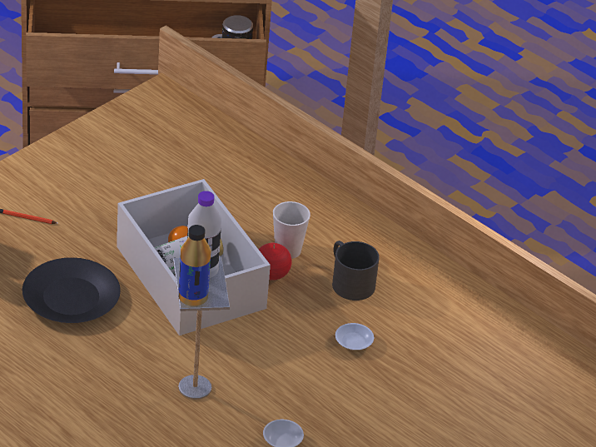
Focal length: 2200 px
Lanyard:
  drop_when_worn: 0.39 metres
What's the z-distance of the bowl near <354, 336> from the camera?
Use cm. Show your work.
True size ≈ 7.6 cm
Endpoints: (335, 336), (373, 336)
Size in the image = 373 - 335 = 38 px
Distance = focal length · true size / size in the image = 2200 · 7.6 / 38 = 440.0 cm
